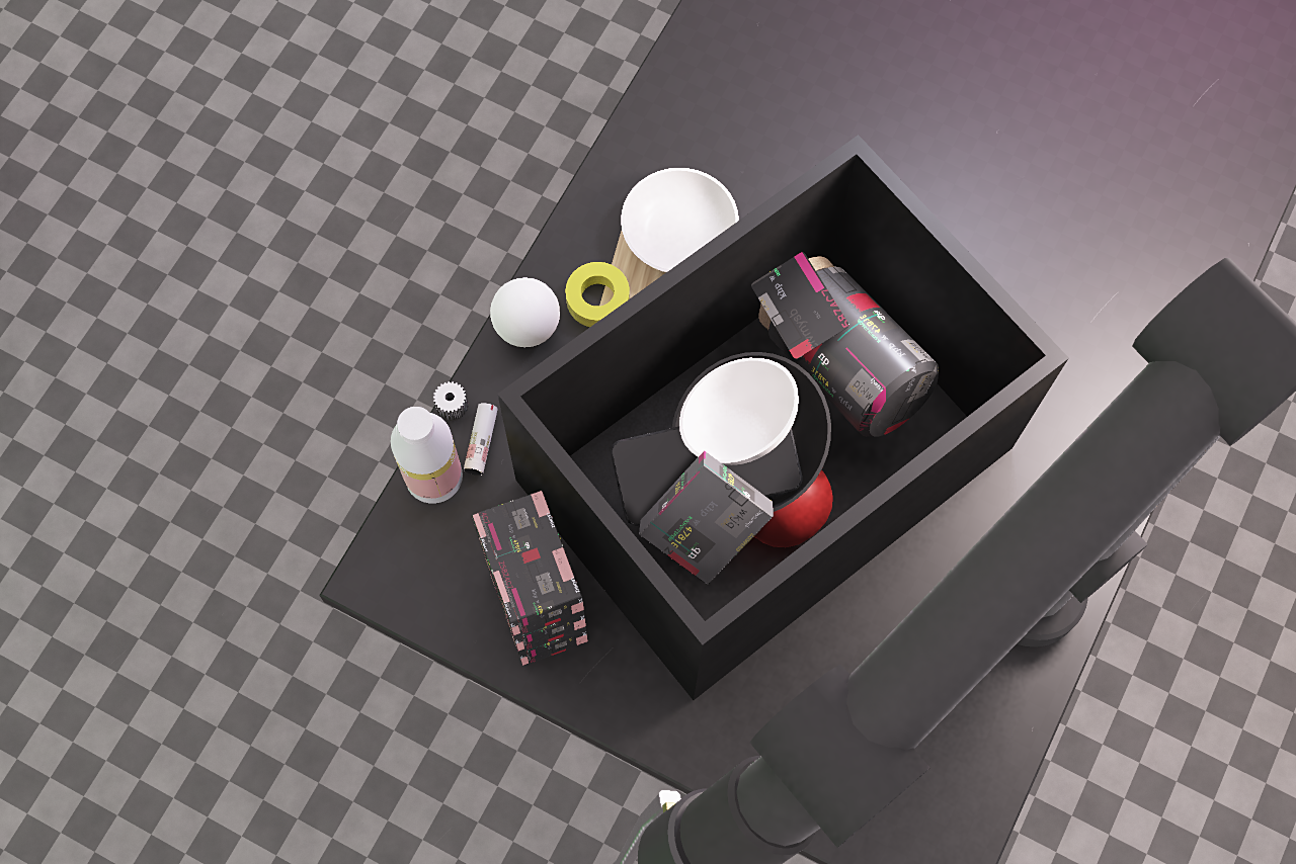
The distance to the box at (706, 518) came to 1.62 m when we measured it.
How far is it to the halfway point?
0.81 m
